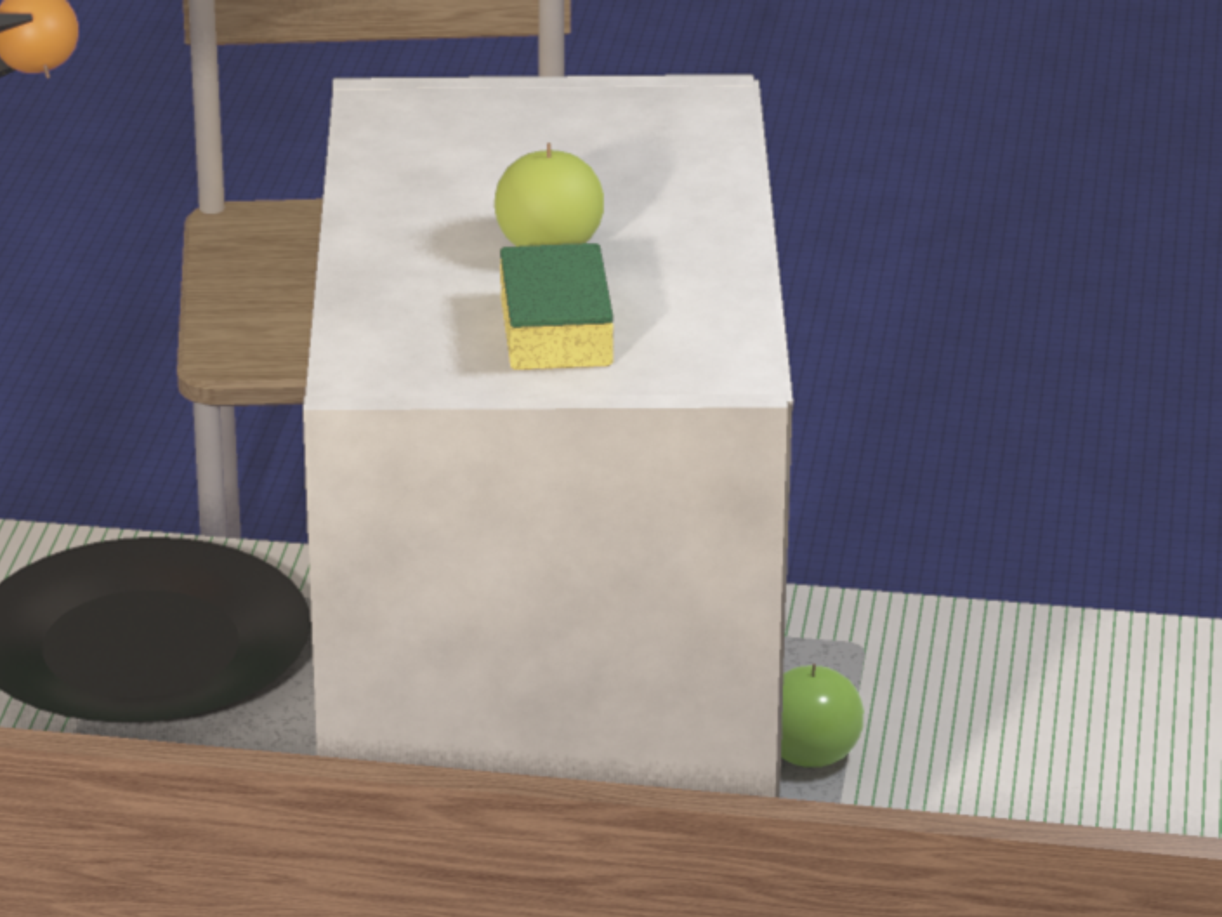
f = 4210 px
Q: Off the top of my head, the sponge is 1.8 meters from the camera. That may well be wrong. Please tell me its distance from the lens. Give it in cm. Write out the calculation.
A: True span ≈ 6.8 cm
Edges: (502, 308), (610, 304)
Span in pixels = √((610 - 502)² + (308 - 304)²) = 108 px
Distance = focal length × true span / span in pixels = 4210 × 6.8 / 108 = 265.1 cm
